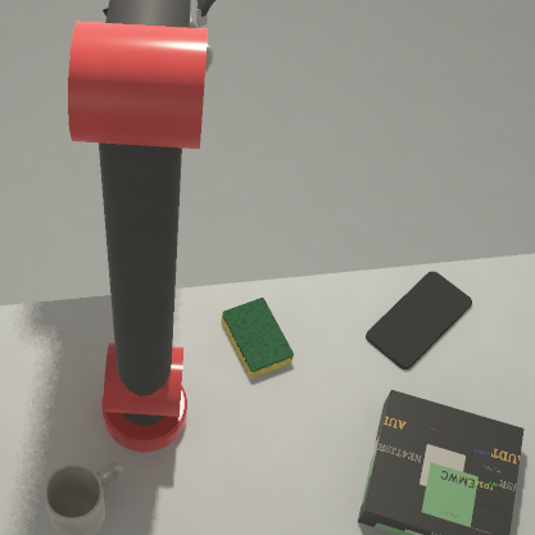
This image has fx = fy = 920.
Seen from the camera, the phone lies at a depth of 128 centimeters.
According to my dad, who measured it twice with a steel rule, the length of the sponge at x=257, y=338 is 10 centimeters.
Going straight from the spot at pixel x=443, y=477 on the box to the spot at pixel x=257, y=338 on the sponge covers 29 centimeters.
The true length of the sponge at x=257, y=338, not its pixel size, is 10 centimeters.
